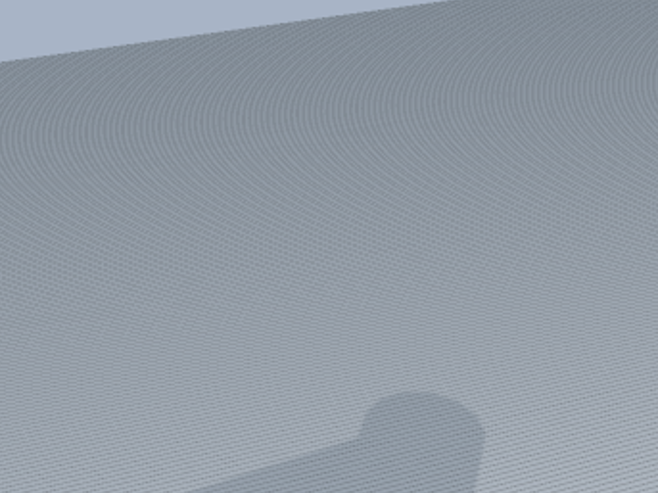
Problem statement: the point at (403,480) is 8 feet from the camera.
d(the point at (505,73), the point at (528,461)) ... 6 feet.
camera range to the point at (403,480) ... 8 feet.
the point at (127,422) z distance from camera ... 9 feet.
